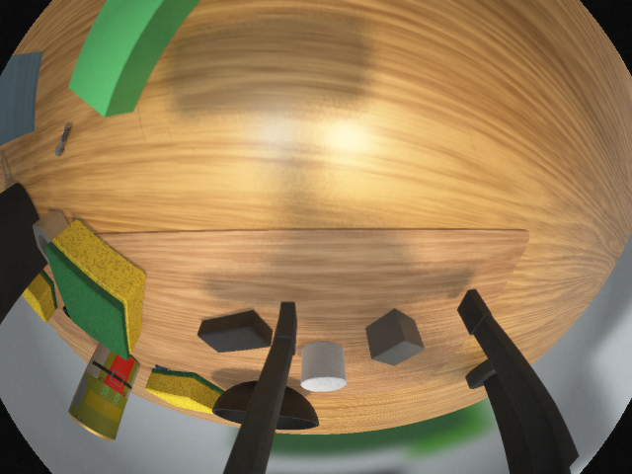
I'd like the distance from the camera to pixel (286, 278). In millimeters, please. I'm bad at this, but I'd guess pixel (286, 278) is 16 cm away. 102
